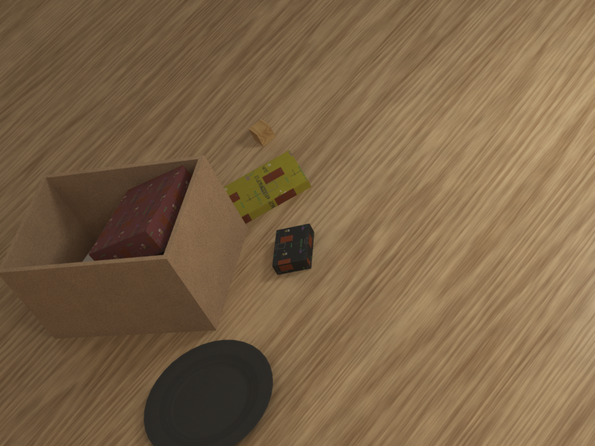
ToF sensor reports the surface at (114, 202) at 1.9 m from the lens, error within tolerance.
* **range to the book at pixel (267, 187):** 1.9 m
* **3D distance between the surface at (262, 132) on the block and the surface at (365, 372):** 0.6 m
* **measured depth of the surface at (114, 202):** 1.9 m
